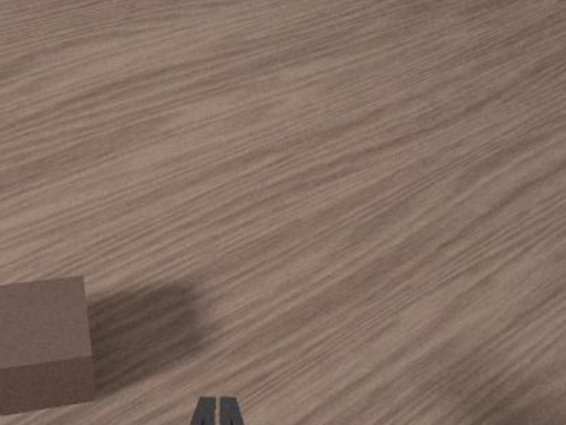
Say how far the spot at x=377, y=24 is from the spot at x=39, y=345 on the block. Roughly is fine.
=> Around 11 in.
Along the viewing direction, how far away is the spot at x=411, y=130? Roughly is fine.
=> Around 13 in.
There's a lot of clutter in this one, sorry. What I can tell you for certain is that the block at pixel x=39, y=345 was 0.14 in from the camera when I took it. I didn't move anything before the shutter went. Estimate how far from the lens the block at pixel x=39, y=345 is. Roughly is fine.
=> 0.14 in can't be right. It looks like about 7 in.
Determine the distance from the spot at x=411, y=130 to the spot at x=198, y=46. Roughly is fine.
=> Around 5 in.
